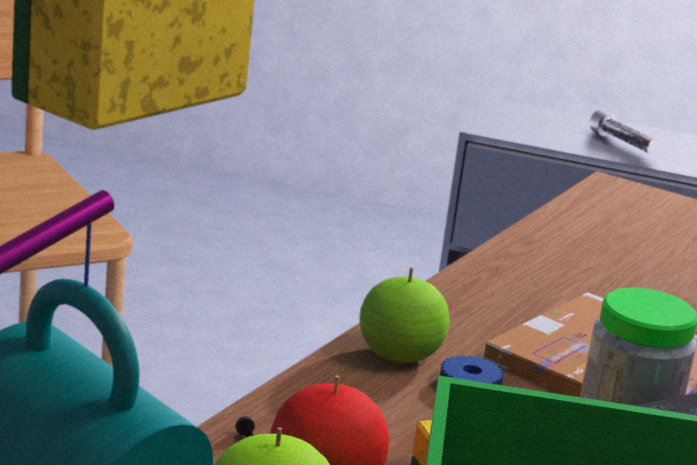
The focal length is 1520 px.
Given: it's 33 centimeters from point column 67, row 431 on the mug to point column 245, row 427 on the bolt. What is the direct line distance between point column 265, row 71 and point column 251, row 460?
271.5 centimeters
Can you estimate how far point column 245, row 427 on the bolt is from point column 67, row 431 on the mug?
33 centimeters
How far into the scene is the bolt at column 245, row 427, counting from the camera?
82.1 centimeters
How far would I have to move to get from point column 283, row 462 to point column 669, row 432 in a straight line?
17.5 centimeters
